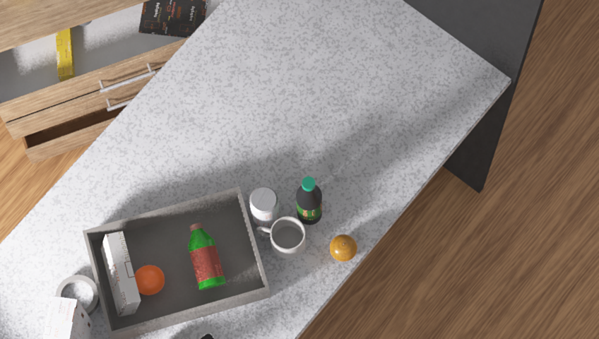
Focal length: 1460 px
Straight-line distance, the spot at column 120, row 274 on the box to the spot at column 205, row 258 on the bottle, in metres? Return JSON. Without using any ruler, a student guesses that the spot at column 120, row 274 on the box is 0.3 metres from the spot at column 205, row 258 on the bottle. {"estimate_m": 0.2}
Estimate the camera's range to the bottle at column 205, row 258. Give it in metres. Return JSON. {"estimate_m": 3.37}
